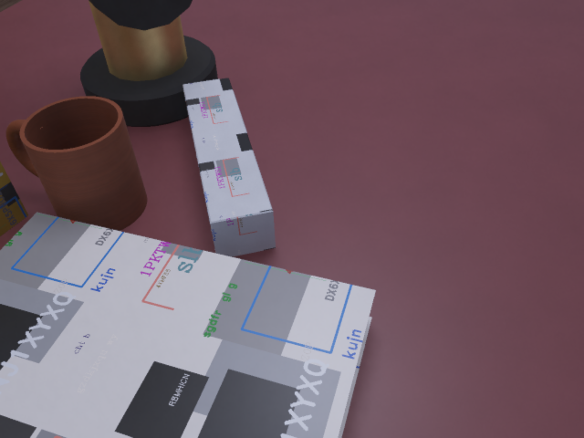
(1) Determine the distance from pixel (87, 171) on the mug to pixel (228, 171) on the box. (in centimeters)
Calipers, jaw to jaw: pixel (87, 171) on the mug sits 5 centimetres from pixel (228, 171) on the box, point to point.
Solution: 5 cm.
